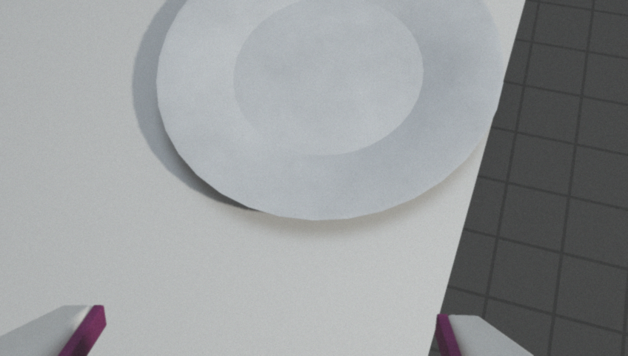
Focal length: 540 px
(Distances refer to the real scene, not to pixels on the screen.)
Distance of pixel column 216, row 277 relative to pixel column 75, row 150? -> 5 inches.
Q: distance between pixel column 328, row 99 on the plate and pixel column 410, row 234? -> 3.8 inches.
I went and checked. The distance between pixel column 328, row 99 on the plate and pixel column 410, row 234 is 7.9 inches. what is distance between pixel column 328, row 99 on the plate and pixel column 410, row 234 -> 7.9 inches.
